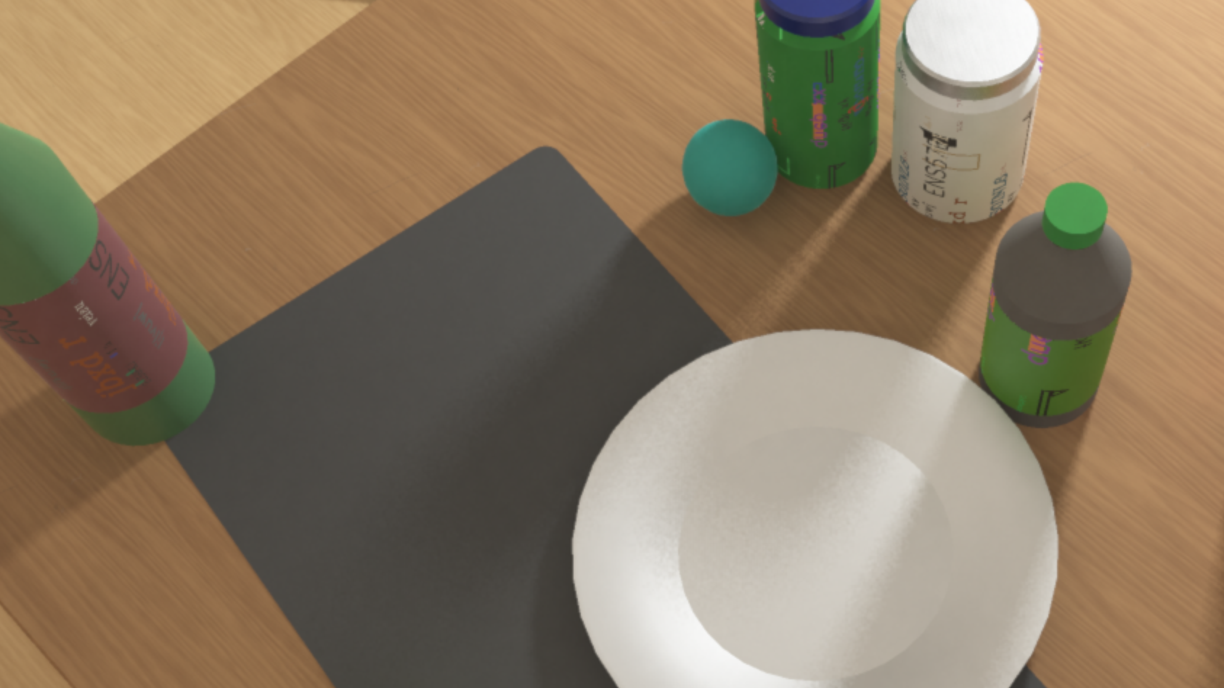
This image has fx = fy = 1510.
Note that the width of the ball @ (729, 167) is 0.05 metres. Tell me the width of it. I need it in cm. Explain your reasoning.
Actual size = 5.0 cm (your figure)
No estimate is needed, so the answer is 5.0 cm.
